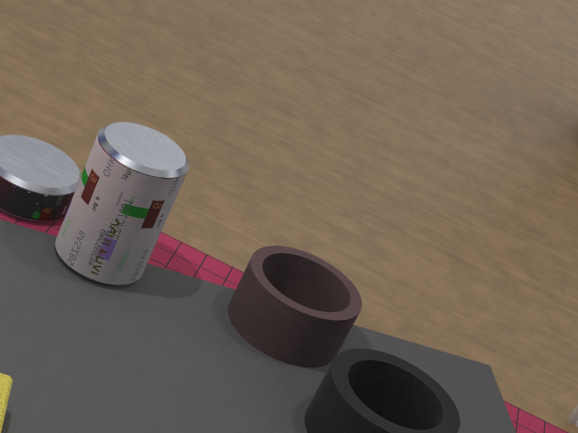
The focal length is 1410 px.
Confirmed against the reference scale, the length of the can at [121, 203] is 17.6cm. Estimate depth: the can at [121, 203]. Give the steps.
Real span ≈ 17.6 cm, as given
Opposite edges: (91, 280), (152, 128)
Span in pixels = √((152 - 91)² + (280 - 128)²) = 164 px
Distance from the camera = focal length × real span / span in pixels = 1410 × 17.6 / 164 = 151.3 cm
